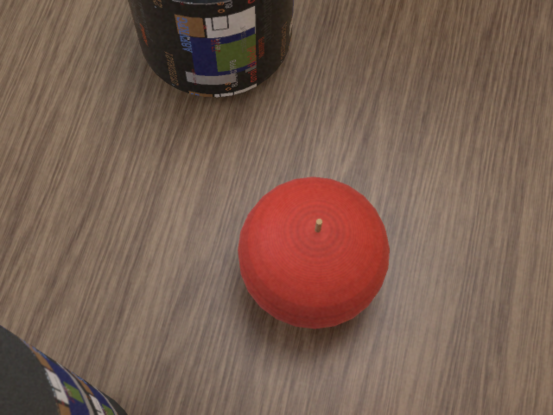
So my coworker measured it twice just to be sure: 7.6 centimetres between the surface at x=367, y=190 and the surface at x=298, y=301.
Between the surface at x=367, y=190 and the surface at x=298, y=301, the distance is 7.6 centimetres.
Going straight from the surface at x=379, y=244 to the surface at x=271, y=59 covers 9.8 centimetres.
